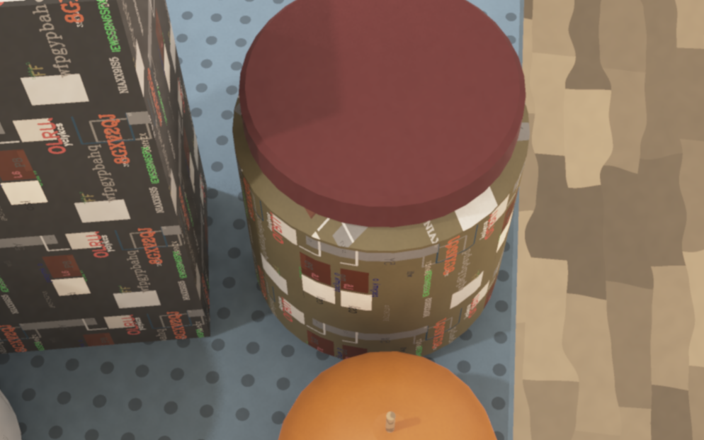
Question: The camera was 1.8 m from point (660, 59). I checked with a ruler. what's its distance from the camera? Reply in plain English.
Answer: I'll go with the given 1.8 m.

